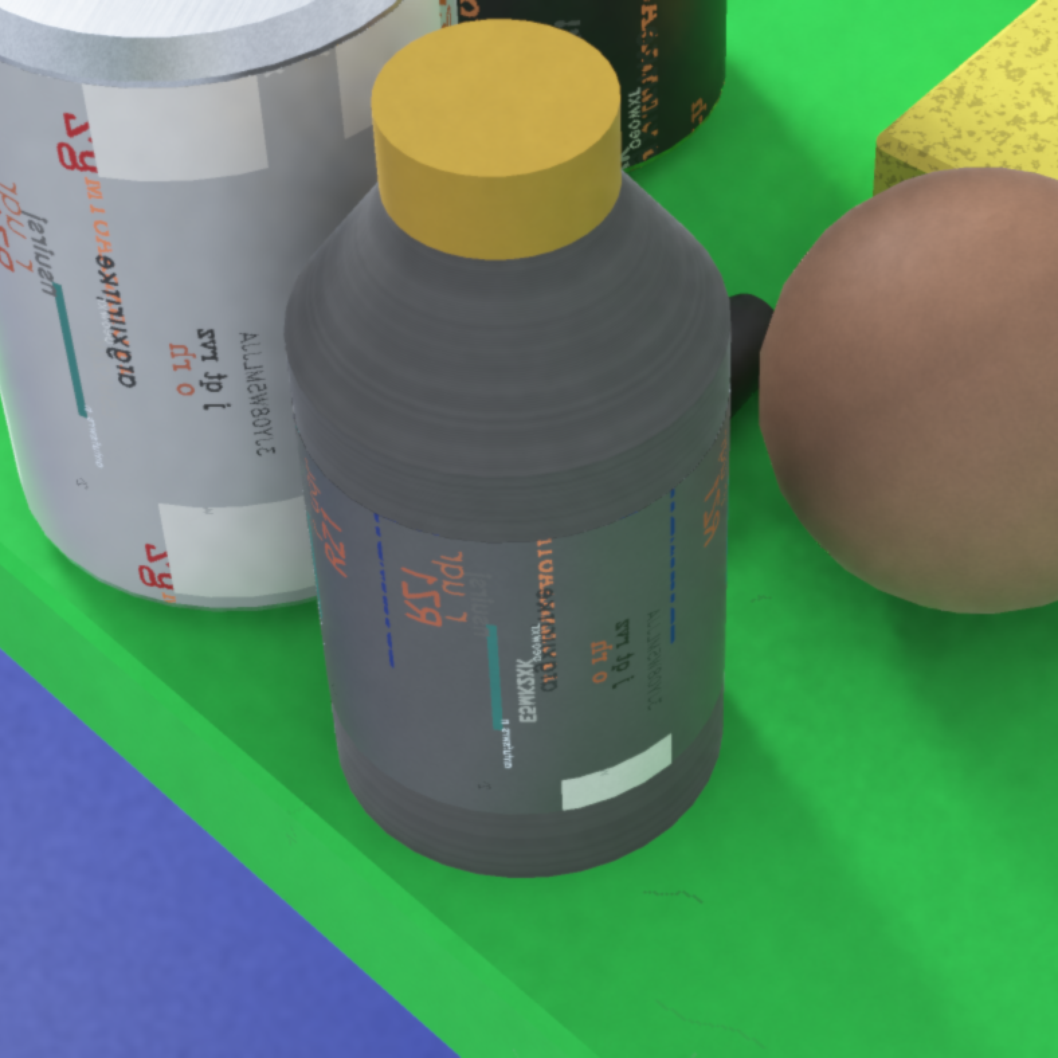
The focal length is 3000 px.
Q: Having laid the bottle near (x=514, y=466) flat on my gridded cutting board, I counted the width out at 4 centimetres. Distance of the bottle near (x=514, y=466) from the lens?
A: about 26.5 centimetres
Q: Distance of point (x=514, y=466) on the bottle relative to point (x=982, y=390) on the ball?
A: about 5.7 centimetres
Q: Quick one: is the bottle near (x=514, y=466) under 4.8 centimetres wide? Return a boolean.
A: true
